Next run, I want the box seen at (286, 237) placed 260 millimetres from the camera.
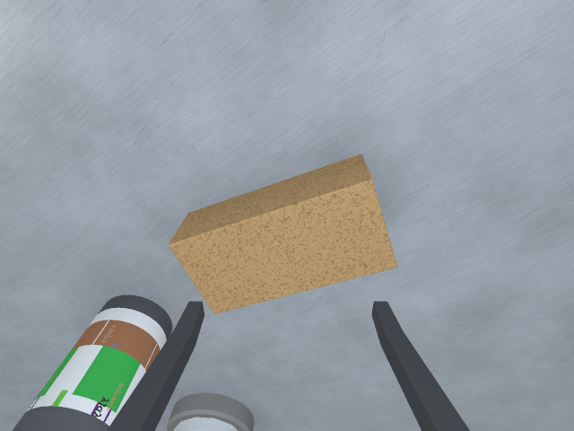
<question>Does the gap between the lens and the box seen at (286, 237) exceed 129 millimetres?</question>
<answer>yes</answer>
